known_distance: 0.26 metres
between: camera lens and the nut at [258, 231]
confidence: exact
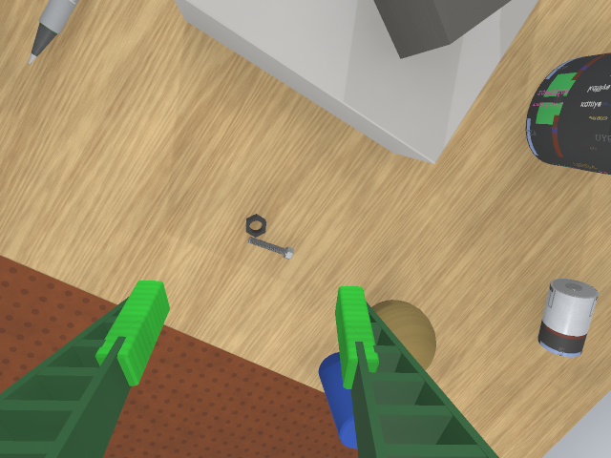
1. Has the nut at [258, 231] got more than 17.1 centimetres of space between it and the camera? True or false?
True
